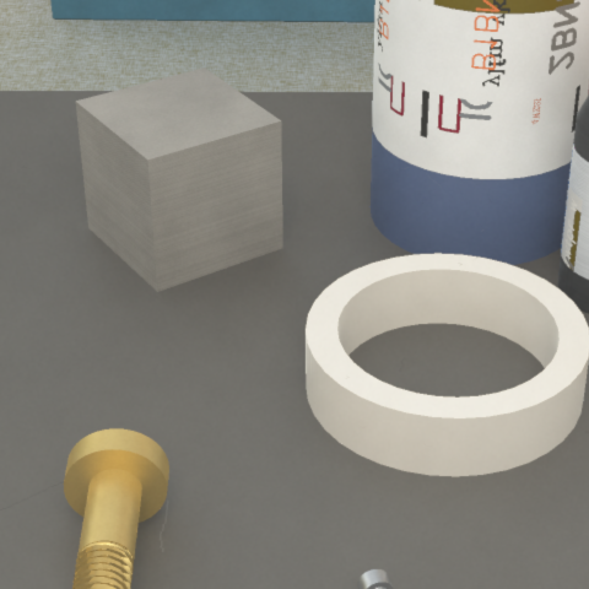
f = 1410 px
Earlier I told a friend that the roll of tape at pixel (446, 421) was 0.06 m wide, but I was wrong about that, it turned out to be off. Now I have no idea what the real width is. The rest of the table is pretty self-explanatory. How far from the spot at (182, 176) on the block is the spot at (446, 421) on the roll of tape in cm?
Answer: 14.8 centimetres
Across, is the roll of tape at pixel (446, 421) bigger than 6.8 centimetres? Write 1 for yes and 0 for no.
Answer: 1
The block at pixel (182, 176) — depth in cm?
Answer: 51.6 centimetres
